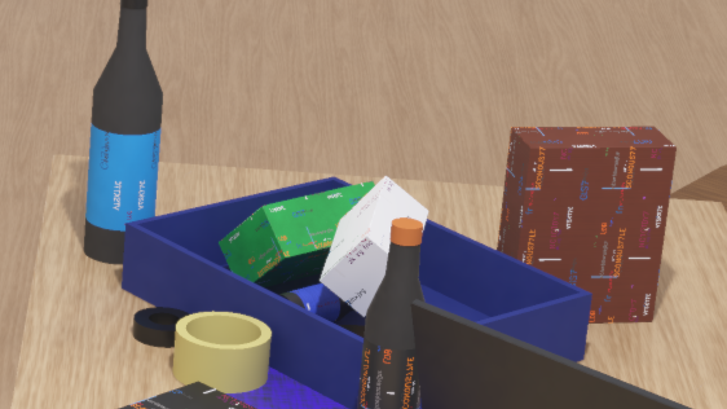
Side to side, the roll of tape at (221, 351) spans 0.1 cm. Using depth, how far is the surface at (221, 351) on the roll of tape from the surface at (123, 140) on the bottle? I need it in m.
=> approx 0.4 m
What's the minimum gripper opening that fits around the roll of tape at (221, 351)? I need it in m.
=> It looks closer to 0.1 m, so I'd double-check that 0.1 cm.
